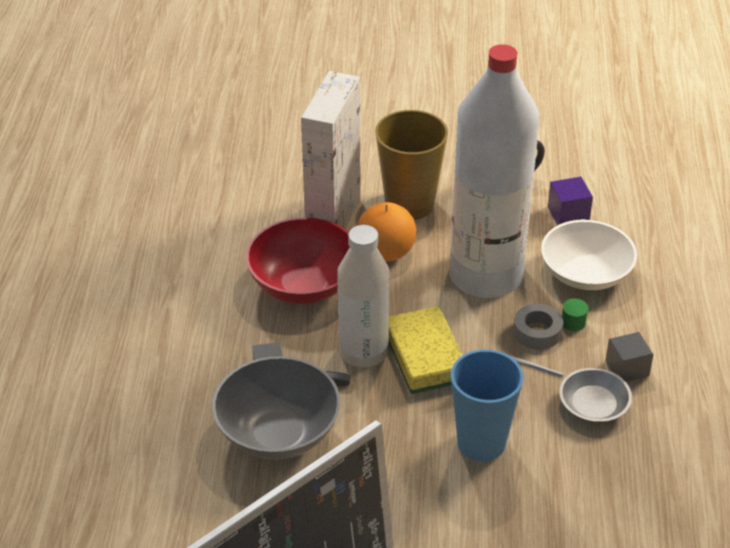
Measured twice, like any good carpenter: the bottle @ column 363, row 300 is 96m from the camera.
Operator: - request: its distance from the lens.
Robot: It looks closer to 1.53m, so I'd double-check that 96m.
